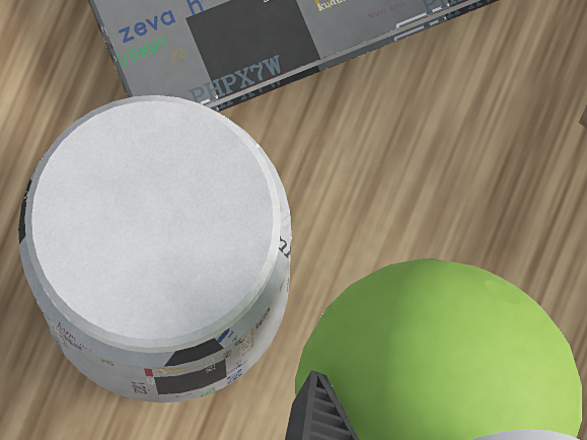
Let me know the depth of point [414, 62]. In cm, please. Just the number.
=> 105.3
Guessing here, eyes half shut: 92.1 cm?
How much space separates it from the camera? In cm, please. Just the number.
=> 105.3
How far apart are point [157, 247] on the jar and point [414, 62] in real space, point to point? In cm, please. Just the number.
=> 15.2
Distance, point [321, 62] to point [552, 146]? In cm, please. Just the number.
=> 7.4
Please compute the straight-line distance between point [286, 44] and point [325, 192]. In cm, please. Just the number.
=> 4.7
